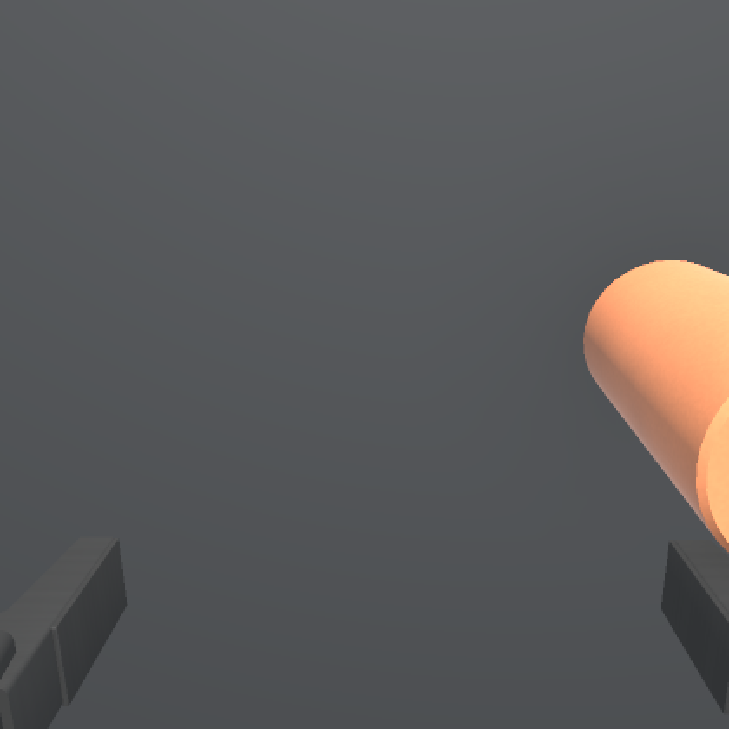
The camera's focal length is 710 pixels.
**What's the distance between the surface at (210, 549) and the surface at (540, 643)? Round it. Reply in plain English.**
Close to 0.09 meters.

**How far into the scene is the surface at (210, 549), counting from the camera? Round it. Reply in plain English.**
About 0.18 meters.

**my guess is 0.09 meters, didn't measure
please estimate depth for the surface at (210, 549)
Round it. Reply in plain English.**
Roughly 0.18 meters.

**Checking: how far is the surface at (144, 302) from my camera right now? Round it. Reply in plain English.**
0.16 meters or so.

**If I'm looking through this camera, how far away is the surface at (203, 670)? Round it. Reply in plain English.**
It's roughly 0.19 meters from the lens.

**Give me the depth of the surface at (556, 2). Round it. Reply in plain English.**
Depth: 0.14 meters.

